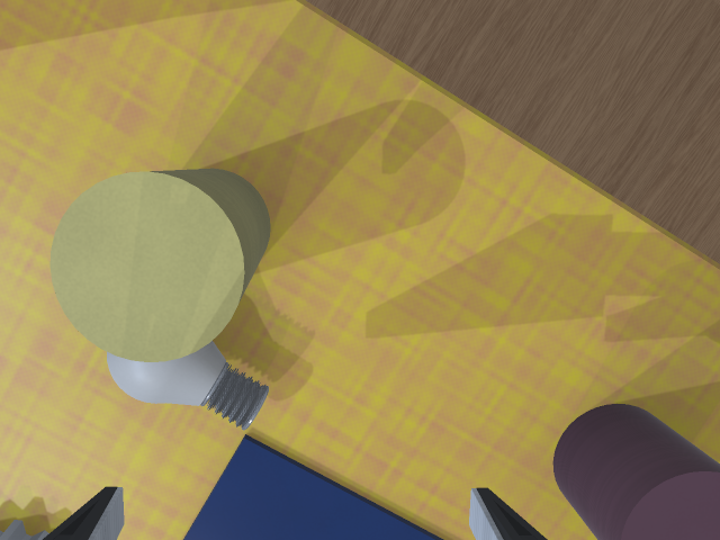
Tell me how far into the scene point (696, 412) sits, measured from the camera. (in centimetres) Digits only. 23.4
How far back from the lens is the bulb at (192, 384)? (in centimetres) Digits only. 18.9
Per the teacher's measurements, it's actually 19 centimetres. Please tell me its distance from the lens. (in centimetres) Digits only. 19
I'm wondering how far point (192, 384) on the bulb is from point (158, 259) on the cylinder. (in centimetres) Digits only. 7.7
